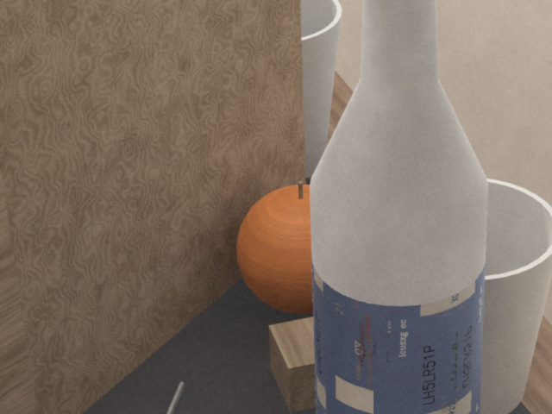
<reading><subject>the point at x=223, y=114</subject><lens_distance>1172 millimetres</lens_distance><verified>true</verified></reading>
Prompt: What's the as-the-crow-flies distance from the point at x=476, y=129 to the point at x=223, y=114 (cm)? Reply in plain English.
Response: Going straight from the point at x=476, y=129 to the point at x=223, y=114 covers 92.1 cm.

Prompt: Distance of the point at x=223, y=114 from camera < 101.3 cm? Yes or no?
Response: no

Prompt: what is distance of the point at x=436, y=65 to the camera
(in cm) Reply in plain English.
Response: The scene depth at the point at x=436, y=65 is 87.7 cm.

